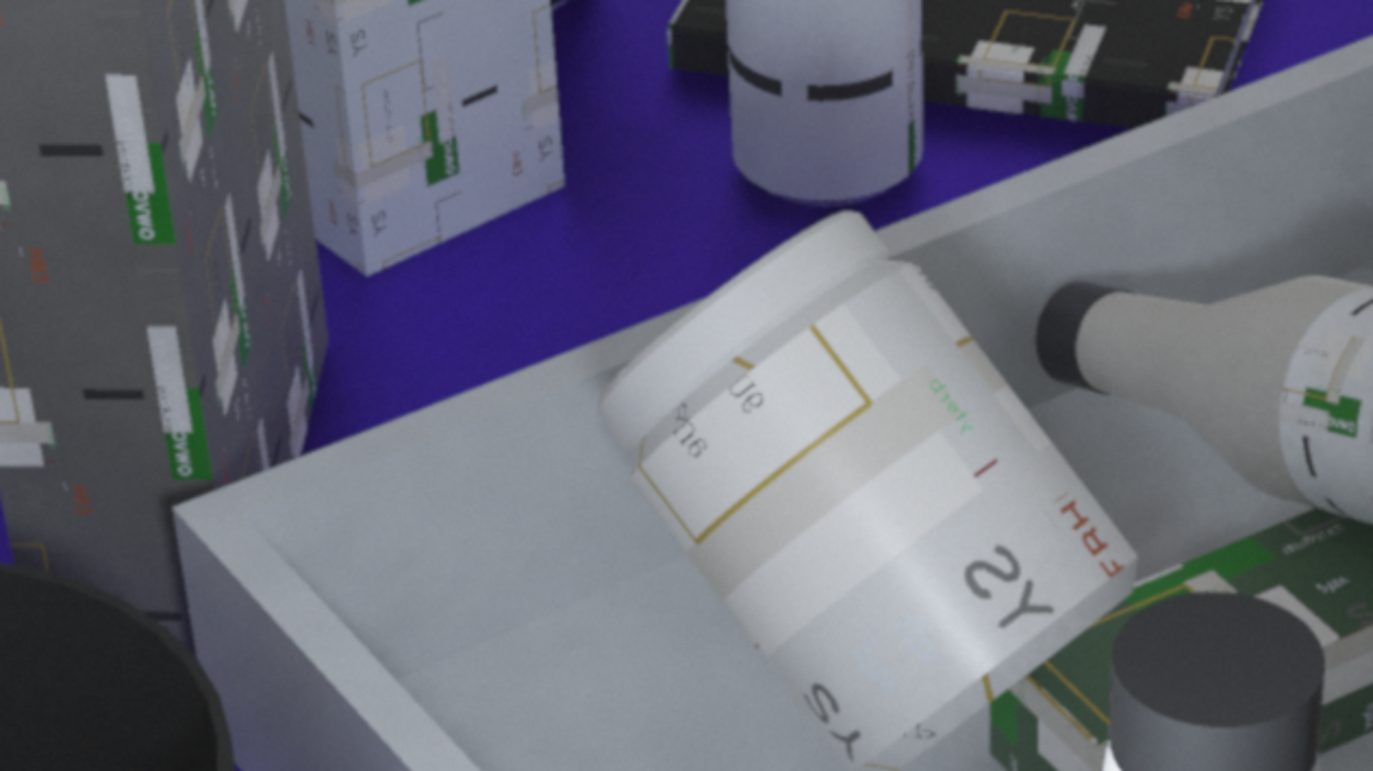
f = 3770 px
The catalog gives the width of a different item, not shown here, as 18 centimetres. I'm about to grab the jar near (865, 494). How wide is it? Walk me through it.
Depth ≈ 86.9 cm
Opposite edges: (713, 293), (1009, 685)
Apparent size = √((1009 - 713)² + (685 - 293)²) = 491 px
Physical size = depth · apparent size / focal length = 86.9 · 491 / 3770 = 11.3 cm
